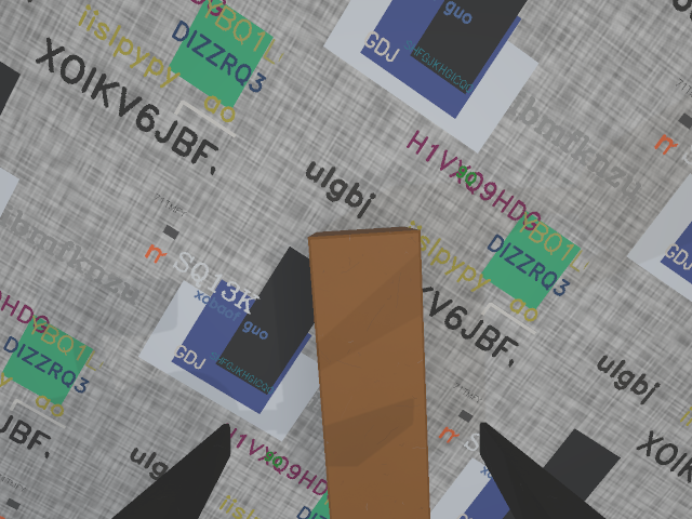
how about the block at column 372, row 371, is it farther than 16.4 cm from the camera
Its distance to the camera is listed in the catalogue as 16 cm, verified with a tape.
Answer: no
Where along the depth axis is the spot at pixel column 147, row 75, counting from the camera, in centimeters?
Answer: 18.7 cm
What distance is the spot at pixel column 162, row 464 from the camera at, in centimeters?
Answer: 21.8 cm
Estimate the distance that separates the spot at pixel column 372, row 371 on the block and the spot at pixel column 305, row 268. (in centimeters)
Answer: 7.2 cm
